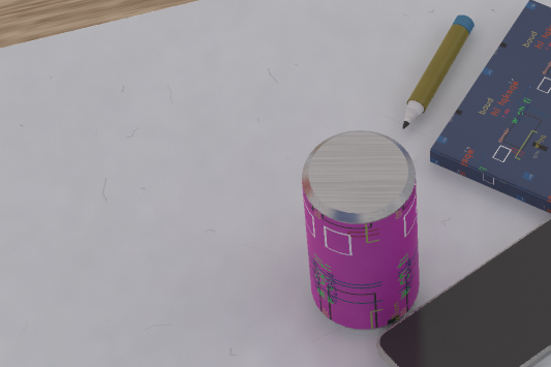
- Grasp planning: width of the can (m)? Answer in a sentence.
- Edge to edge, the can spans 0.07 m.
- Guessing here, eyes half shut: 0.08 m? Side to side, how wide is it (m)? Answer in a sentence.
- Edge to edge, the can spans 0.07 m.
